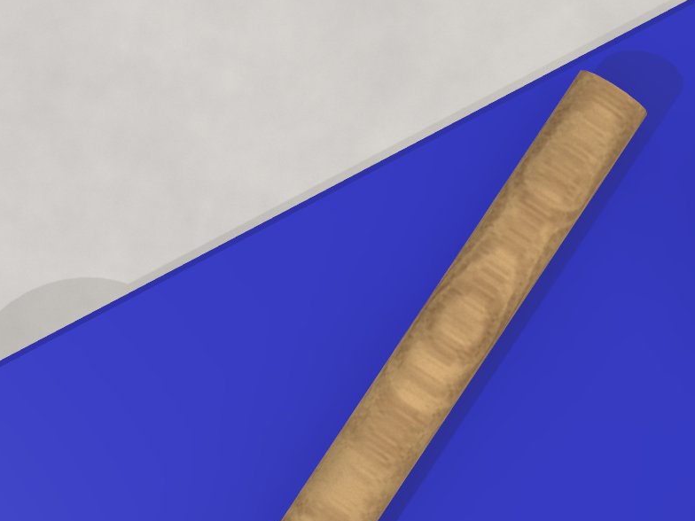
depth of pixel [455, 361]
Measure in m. 0.735
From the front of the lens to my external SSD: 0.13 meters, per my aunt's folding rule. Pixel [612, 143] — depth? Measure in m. 0.74
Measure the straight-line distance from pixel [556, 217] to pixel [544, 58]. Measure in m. 0.674
